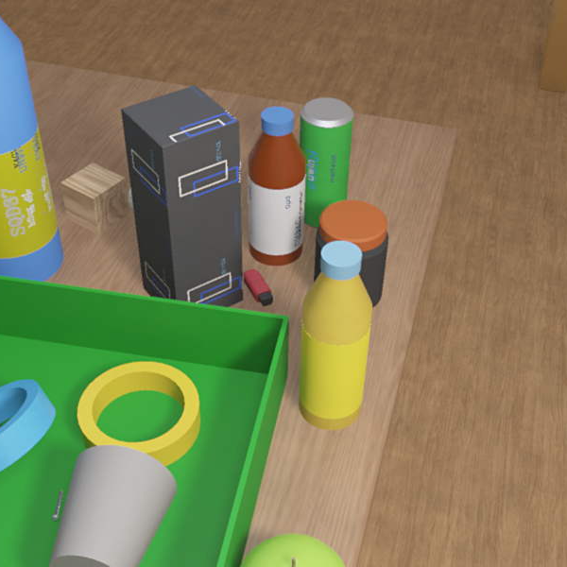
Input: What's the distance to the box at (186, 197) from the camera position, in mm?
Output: 741 mm
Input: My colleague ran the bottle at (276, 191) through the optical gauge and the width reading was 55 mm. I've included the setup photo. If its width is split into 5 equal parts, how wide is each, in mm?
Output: 11 mm
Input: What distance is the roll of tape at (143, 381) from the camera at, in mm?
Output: 768 mm
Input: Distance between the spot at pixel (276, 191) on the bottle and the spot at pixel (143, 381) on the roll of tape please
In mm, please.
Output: 221 mm
